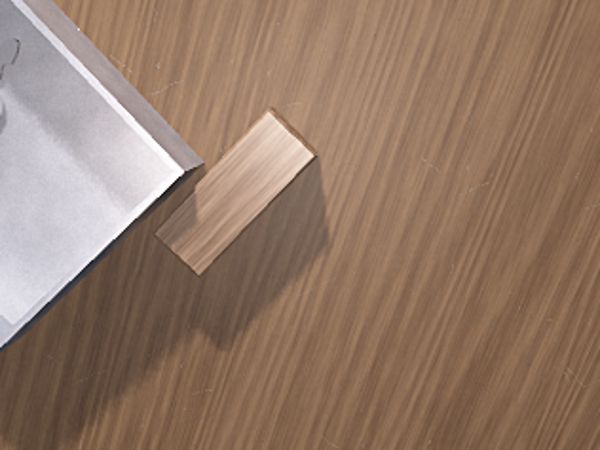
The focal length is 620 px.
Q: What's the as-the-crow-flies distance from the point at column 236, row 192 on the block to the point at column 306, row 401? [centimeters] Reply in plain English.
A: That's roughly 12.1cm.
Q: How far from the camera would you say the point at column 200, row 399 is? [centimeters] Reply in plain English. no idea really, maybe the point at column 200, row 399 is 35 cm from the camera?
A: The camera is 32.3cm from the point at column 200, row 399.
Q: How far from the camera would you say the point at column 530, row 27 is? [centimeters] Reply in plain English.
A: Its depth is about 28.3cm.
